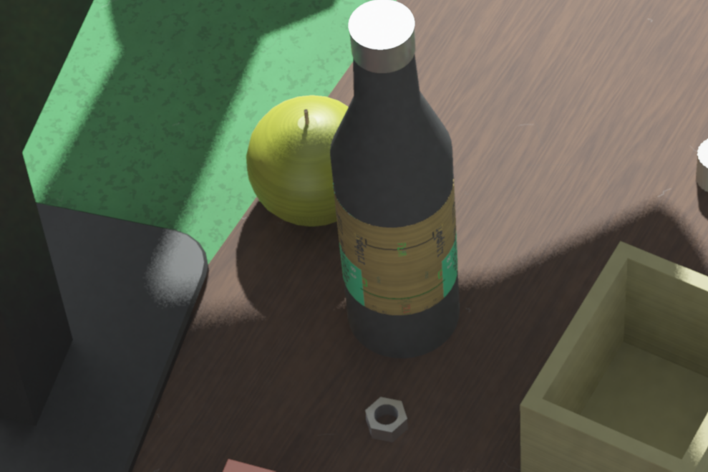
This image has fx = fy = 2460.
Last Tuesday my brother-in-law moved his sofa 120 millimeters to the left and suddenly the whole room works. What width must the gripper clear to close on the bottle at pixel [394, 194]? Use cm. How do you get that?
Depth ~ 119.7 cm
Edge pixels: (333, 184), (453, 173)
Size in pixels = sqrt((453 - 333)**2 + (184 - 173)**2) = 121 px
Real size = depth * size in pixels / focal length = 119.7 * 121 / 2460 = 5.9 cm
